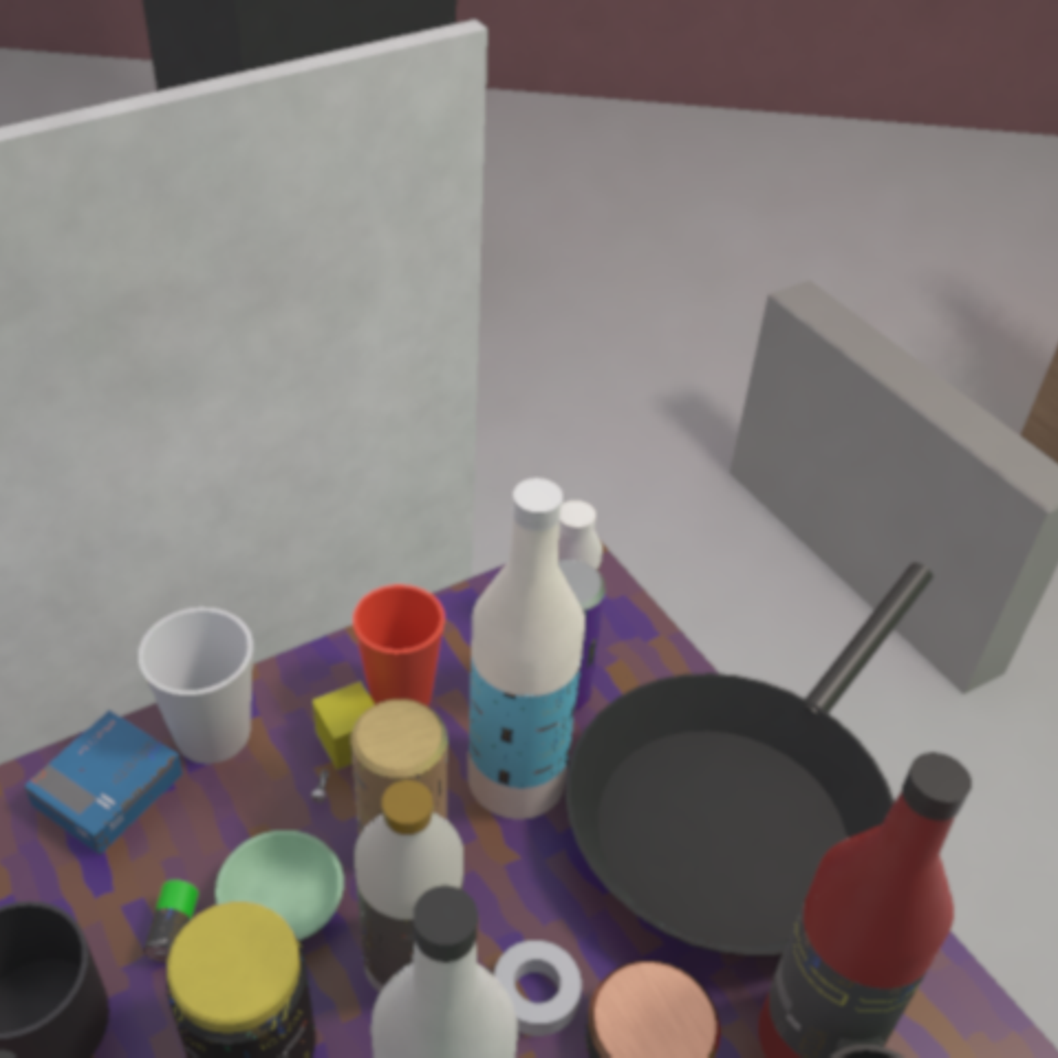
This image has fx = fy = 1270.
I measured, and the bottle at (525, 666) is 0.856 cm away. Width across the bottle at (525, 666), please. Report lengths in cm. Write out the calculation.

0.856 cm can't be right, so I'll go by the picture.
Distance ≈ 85.6 cm
Edges: (472, 646), (580, 649)
Apparent span = sqrt((580 - 472)^2 + (649 - 646)^2) = 108 px
Actual span = distance * apparent span / focal length = 85.6 * 108 / 1270 = 7.3 cm
